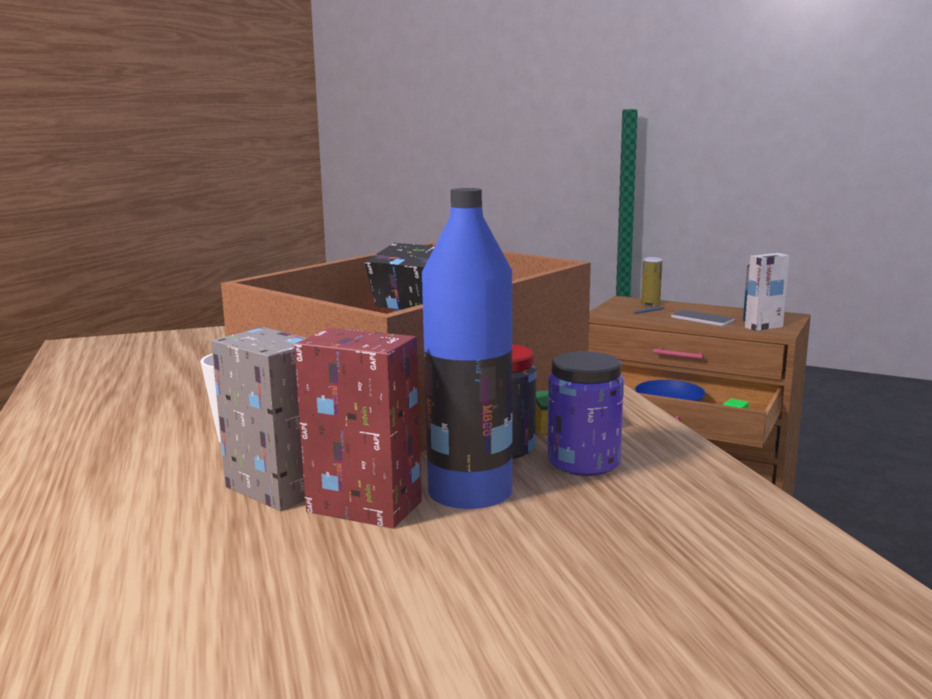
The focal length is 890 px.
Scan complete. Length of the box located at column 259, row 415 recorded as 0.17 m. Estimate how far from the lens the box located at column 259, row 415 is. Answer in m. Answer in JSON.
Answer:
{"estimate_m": 0.841}
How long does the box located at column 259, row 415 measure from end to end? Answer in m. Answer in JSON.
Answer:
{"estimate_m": 0.17}
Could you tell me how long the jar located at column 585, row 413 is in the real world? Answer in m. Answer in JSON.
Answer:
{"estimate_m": 0.129}
